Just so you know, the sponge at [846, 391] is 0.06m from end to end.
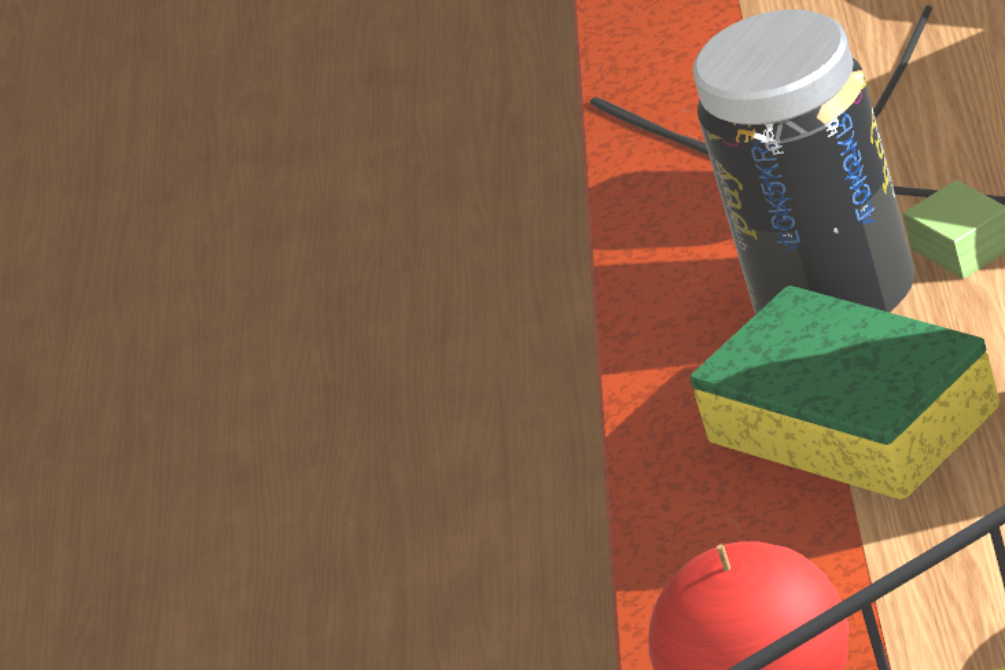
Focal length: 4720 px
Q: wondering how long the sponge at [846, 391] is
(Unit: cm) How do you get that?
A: True span ≈ 6.0 cm (from the question)
There's nothing to calculate: the length is 6.0 cm.
